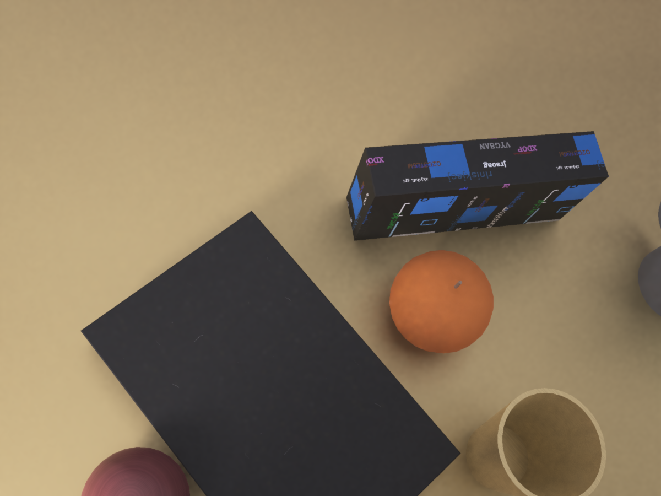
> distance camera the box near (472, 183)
482 mm
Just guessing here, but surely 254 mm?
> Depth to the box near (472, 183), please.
482 mm
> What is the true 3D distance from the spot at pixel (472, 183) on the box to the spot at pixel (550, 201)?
89 mm
